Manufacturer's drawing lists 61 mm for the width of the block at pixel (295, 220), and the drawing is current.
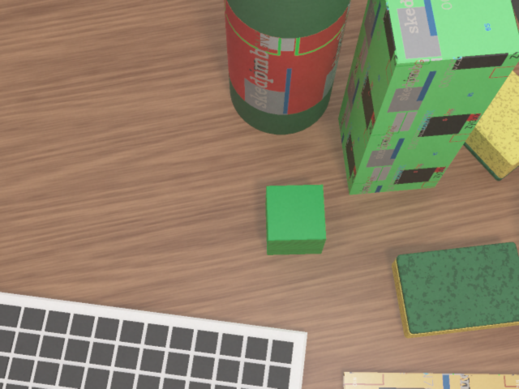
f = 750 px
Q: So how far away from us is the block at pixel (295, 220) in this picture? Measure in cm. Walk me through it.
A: True size = 6.1 cm (given)
Endpoints: (266, 220), (325, 219)
Size in the image = sqrt((325 - 266)^2 + (220 - 219)^2) = 59 px
Distance from the camera = focal length * true size / size in the image = 750 * 6.1 / 59 = 77.5 cm
